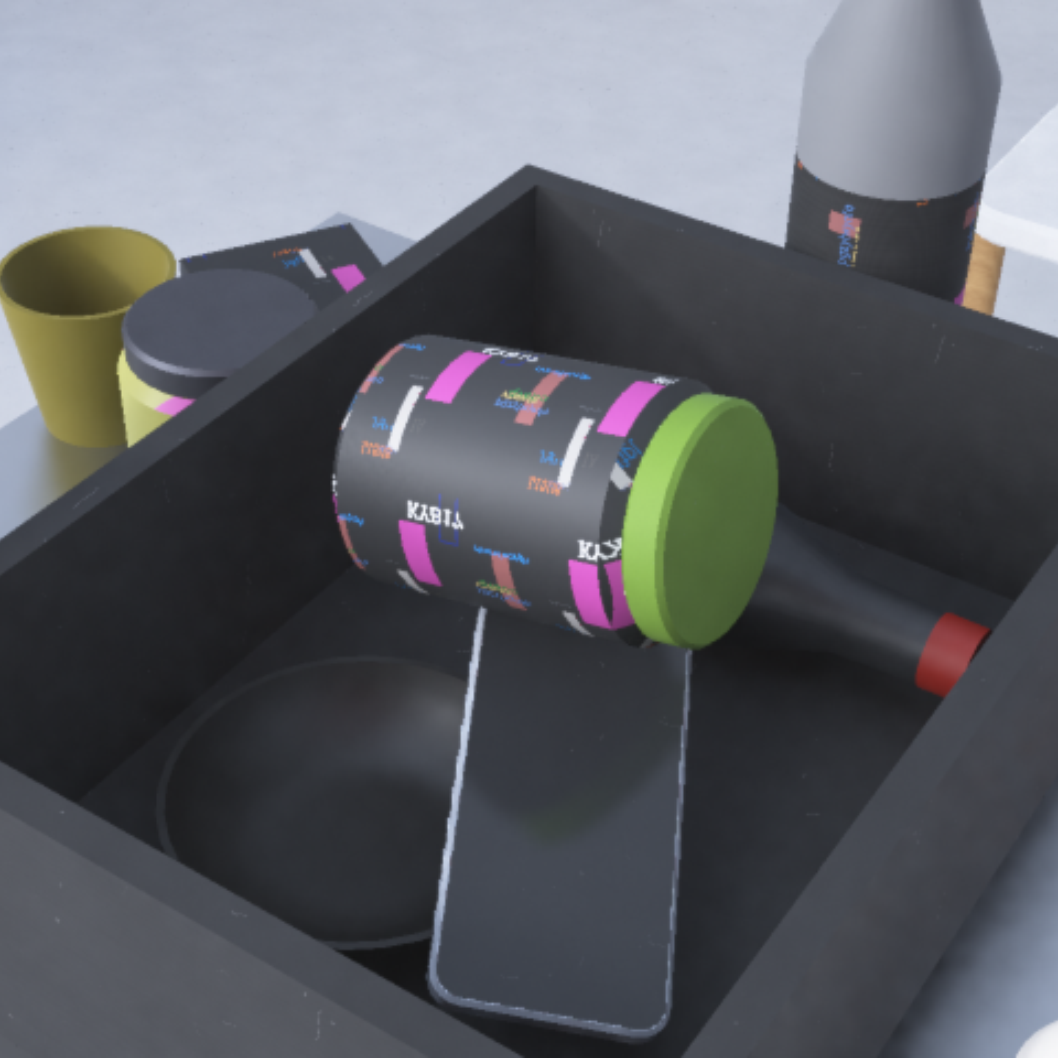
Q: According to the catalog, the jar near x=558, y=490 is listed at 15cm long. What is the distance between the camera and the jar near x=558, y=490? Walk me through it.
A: True size = 15.0 cm (as stated)
Edges: (340, 432), (770, 539)
Size in the image = sqrt((770 - 340)^2 + (539 - 432)^2) = 443 px
Focal length ≈ 1980 px
Depth = focal length * true size / size in the image = 1980 * 15.0 / 443 = 67.0 cm
